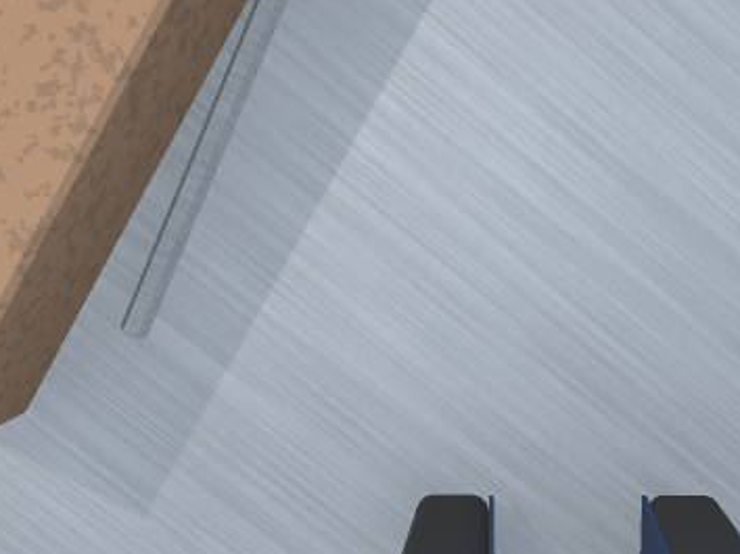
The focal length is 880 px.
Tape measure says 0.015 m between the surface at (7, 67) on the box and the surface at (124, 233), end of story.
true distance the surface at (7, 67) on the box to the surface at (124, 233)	0.015 m
